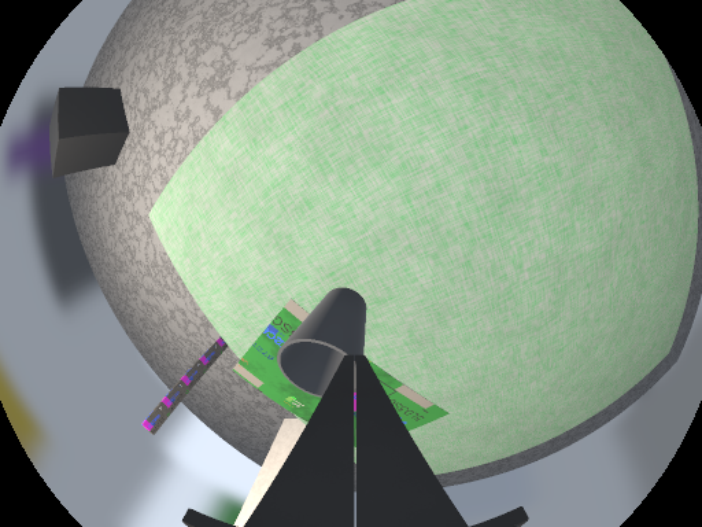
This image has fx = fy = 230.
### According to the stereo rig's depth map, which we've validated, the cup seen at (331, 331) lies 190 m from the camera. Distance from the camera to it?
That 190 m doesn't fit this picture. I'd estimate 188 mm.

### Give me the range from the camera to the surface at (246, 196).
~260 mm.

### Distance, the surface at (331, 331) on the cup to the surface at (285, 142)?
~201 mm.

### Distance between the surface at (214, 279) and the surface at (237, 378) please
~2266 mm.

